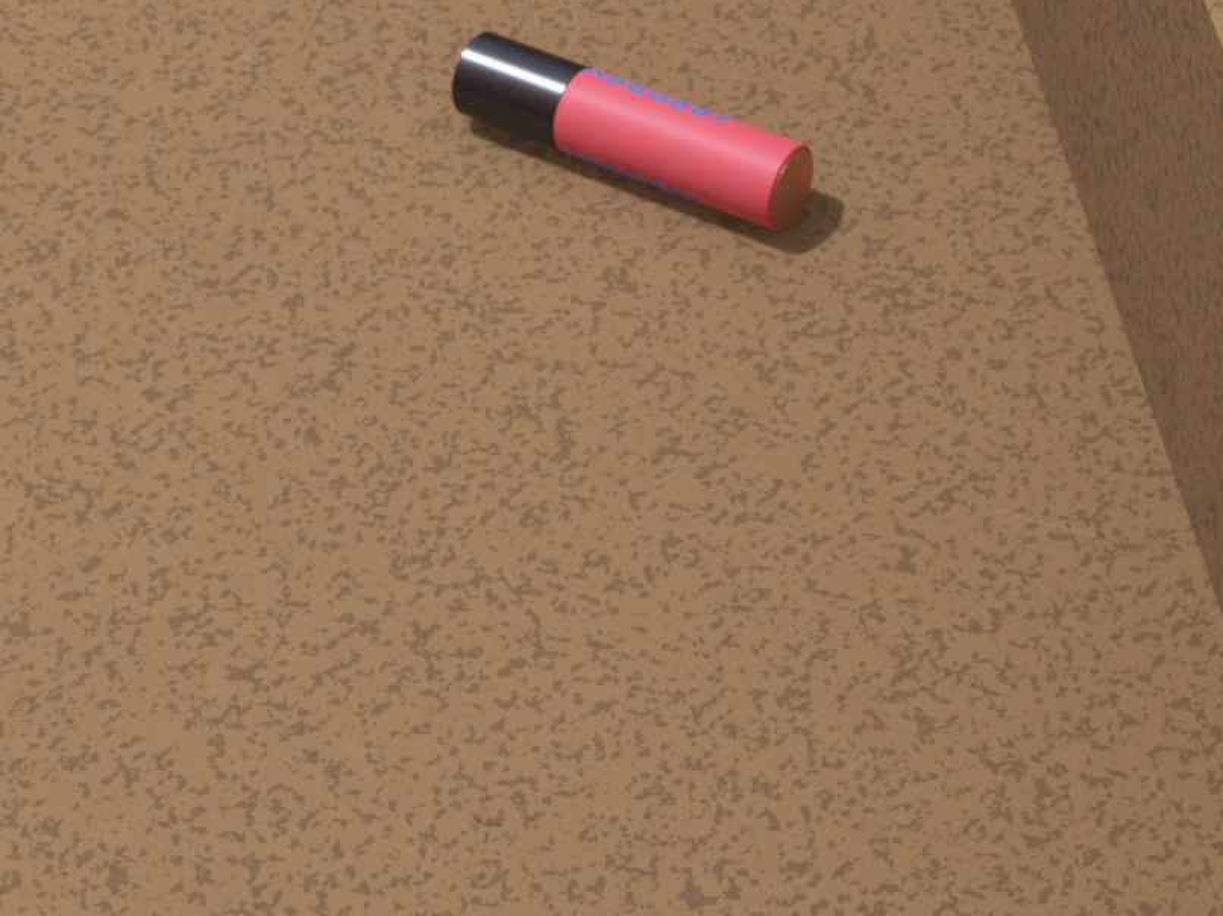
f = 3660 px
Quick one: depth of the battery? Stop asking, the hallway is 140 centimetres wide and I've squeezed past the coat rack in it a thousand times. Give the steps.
Actual span ≈ 4.5 cm
Edges: (458, 65), (806, 194)
Span in pixels = √((806 - 458)² + (194 - 65)²) = 371 px
Distance = focal length · actual span / span in pixels = 3660 · 4.5 / 371 = 44.4 cm
